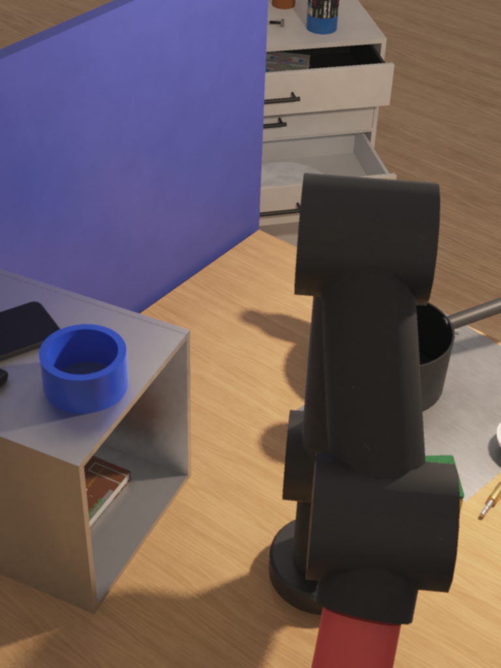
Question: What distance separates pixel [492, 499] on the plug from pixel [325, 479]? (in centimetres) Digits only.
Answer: 65.6

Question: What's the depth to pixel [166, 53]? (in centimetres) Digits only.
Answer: 149.7

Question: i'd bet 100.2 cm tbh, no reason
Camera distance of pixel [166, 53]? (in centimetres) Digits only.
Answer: 149.7

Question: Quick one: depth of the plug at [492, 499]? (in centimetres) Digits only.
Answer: 140.5

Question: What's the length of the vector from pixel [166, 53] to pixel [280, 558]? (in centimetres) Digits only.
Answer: 70.4

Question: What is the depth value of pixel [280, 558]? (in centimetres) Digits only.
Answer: 129

